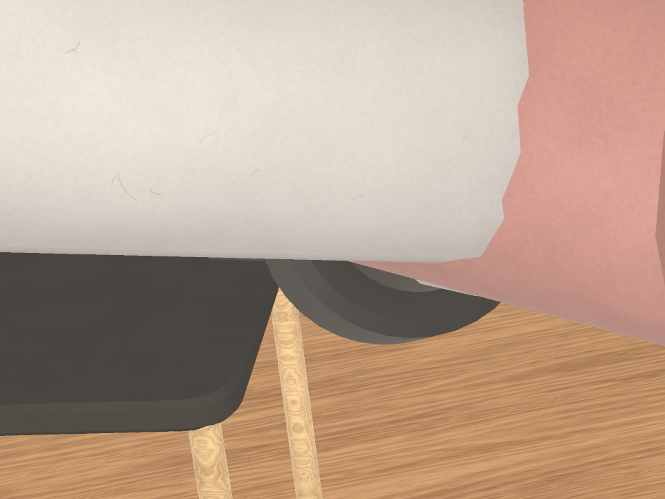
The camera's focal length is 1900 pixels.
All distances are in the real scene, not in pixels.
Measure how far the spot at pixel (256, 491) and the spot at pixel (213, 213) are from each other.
Approximately 200 cm.
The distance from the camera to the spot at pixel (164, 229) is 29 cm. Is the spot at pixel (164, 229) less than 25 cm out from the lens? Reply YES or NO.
NO
